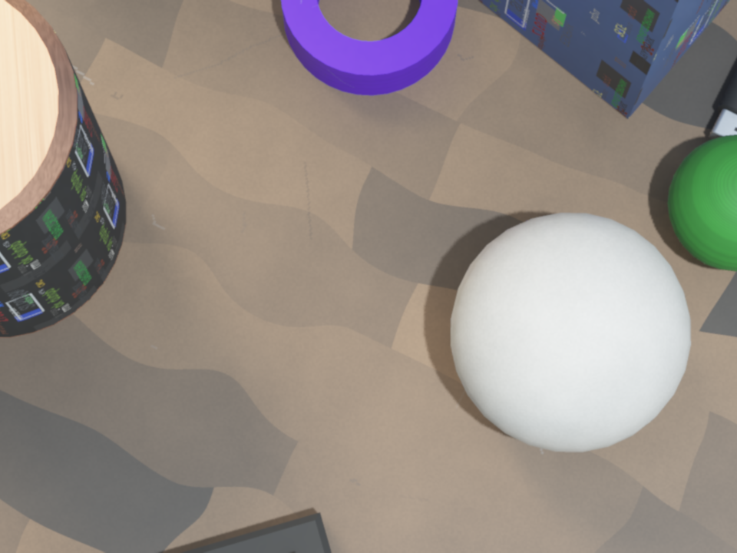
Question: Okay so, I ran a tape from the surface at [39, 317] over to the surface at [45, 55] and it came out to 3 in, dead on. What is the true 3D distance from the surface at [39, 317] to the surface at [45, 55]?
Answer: 3 in

